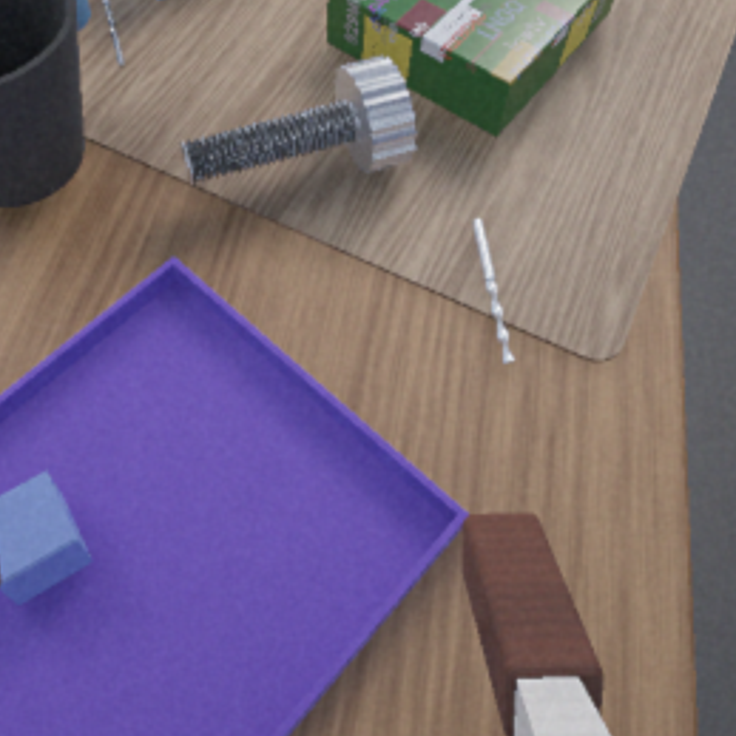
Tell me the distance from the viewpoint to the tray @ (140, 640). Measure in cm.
29.7 cm

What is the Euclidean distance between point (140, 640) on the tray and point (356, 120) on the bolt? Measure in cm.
21.3 cm

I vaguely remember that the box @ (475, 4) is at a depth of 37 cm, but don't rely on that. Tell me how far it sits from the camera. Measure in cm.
39.1 cm

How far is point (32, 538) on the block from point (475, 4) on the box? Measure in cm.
29.3 cm

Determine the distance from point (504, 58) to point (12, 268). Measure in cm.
23.1 cm

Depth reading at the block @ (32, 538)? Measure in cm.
28.2 cm

